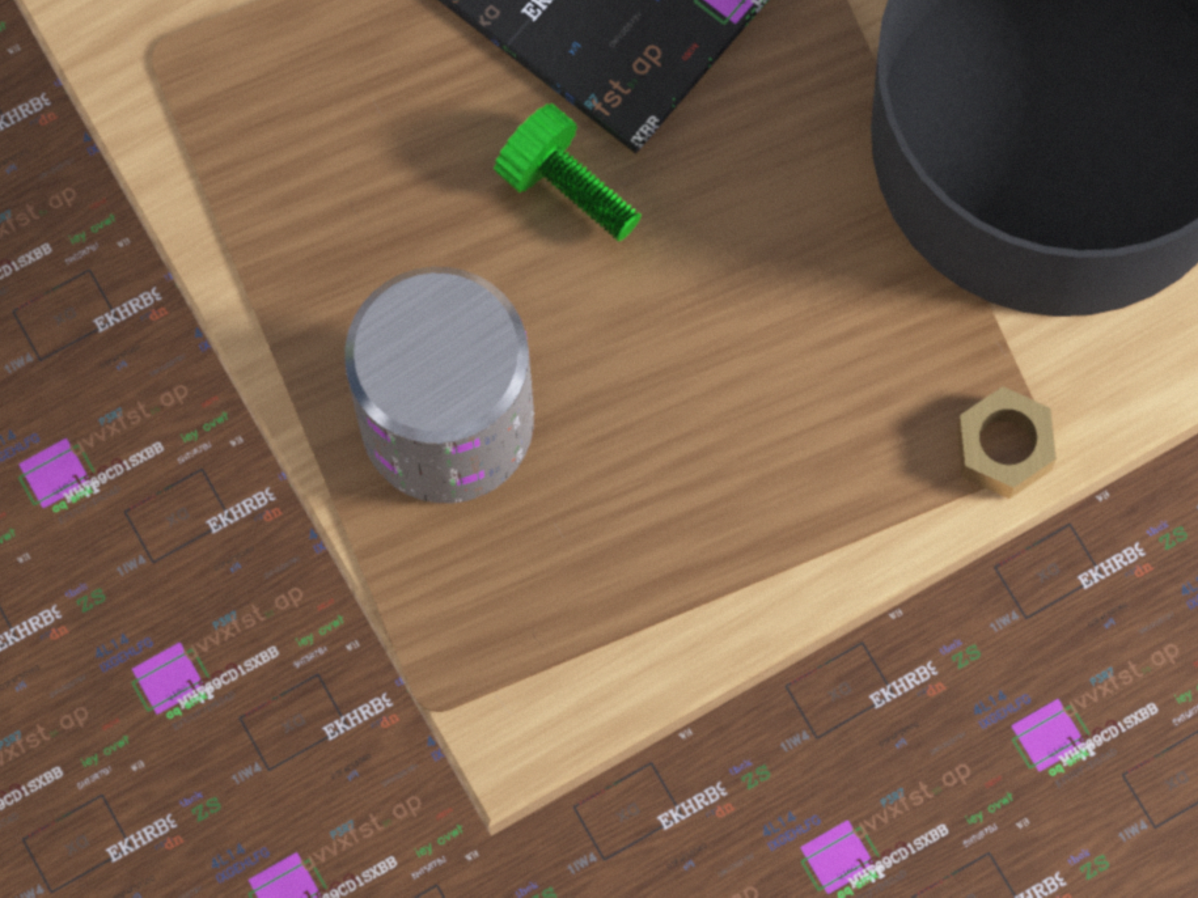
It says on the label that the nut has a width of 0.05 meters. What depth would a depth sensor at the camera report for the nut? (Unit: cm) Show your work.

True size ≈ 5.0 cm (your figure)
Endpoints: (959, 421), (1053, 464)
Apparent size = sqrt((1053 - 959)^2 + (464 - 421)^2) = 103 px
Focal length ≈ 4130 px
Distance from the camera = focal length * true size / apparent size = 4130 * 5.0 / 103 = 200.5 cm
